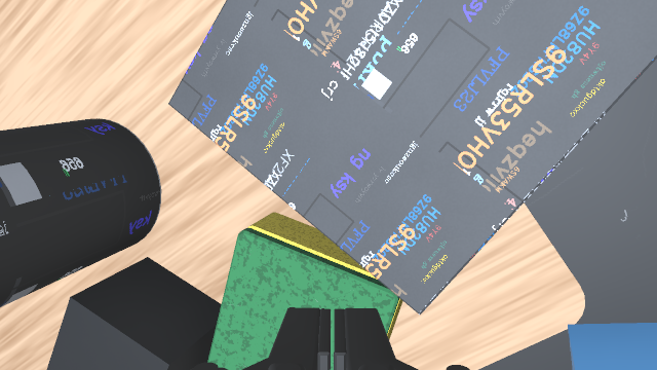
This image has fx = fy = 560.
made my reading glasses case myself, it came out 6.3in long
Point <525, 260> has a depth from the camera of 8.7in.
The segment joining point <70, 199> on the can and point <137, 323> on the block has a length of 2.4in.
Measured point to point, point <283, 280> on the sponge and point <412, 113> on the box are 3.4in apart.
